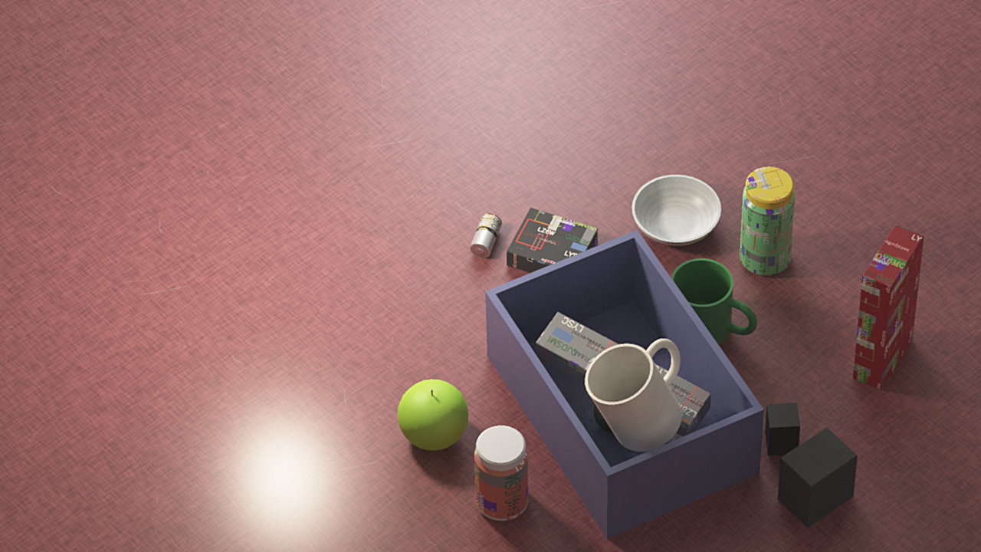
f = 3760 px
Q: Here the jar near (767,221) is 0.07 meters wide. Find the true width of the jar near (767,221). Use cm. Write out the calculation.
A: Physical span ≈ 7.0 cm (from the question)
Answer: 7.0 cm
